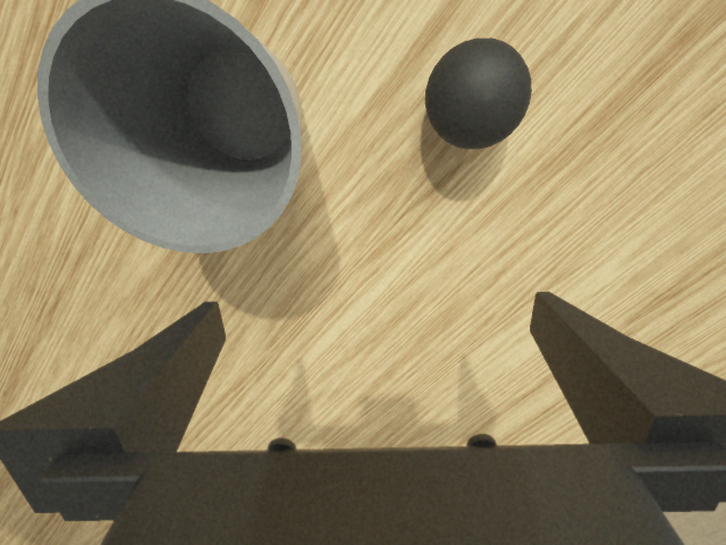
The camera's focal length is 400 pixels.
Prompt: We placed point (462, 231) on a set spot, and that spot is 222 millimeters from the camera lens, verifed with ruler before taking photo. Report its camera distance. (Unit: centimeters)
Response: 22.2 cm

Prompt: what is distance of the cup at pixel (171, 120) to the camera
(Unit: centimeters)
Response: about 17.7 cm

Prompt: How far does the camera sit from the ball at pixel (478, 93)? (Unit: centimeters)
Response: about 15 cm

